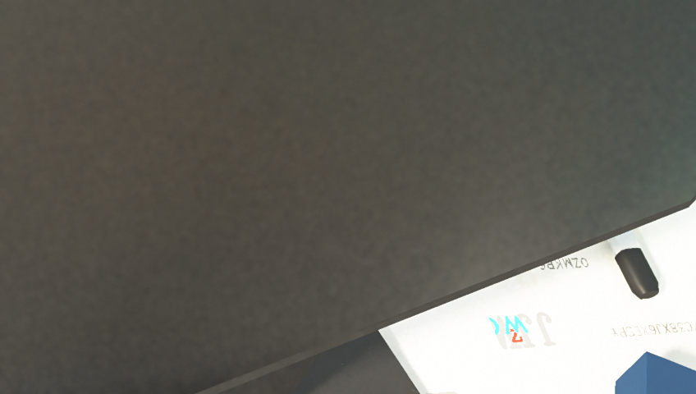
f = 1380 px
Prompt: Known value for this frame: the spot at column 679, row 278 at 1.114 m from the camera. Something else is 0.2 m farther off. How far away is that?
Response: 1.314 m

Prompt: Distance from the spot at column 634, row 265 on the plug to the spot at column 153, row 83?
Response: 0.7 m

